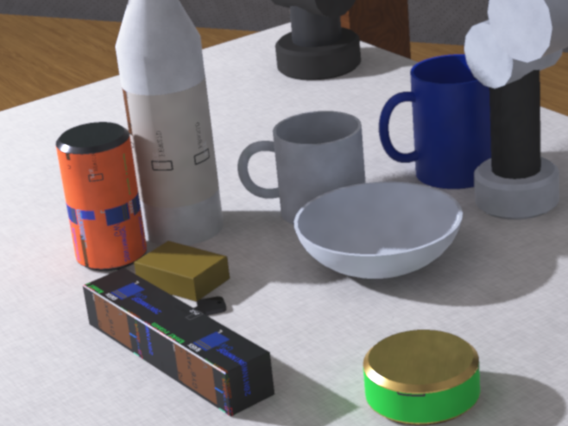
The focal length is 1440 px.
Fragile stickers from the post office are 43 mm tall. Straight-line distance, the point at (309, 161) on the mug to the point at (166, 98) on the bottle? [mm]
approx 144 mm

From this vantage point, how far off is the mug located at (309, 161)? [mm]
It's about 1313 mm away.

